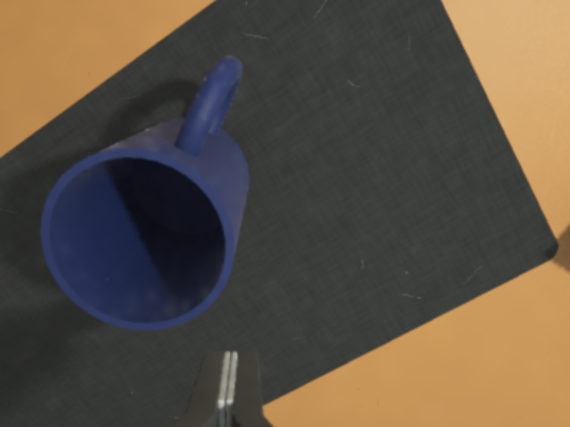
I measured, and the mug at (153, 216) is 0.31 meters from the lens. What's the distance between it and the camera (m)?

0.31 m

